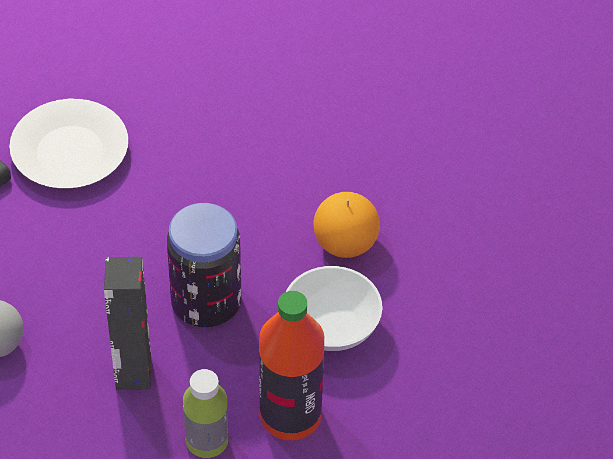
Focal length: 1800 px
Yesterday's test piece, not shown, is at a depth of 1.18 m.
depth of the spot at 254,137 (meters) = 2.26
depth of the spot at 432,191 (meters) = 2.21
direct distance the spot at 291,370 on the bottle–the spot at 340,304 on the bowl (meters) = 0.23
